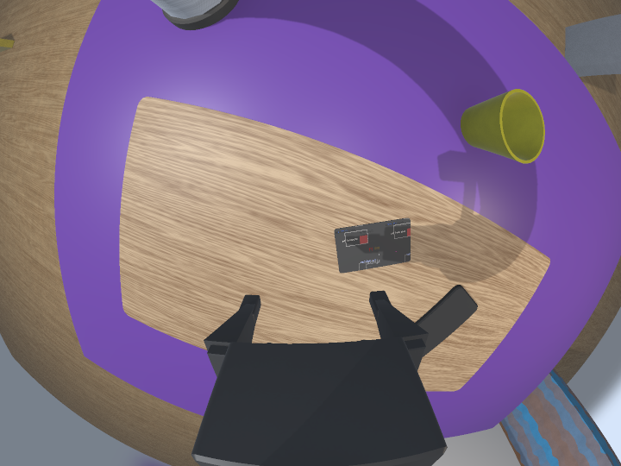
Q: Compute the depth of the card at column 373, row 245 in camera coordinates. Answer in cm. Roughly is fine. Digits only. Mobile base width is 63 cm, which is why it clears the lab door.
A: 27
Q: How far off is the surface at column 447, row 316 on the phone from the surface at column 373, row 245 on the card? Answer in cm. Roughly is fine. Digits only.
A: 16
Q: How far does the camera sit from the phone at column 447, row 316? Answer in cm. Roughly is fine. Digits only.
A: 30
